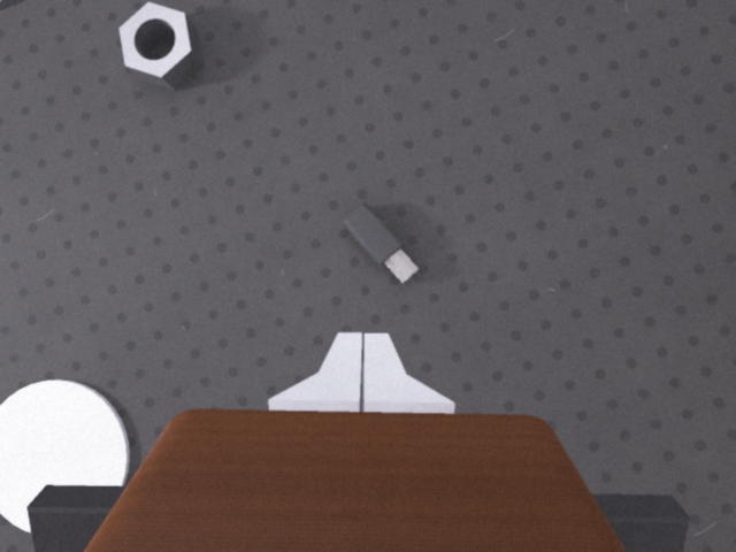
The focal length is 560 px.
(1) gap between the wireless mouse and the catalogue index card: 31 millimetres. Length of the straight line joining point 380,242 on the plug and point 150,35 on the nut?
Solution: ~183 millimetres
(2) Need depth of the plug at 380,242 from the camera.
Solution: ~301 millimetres
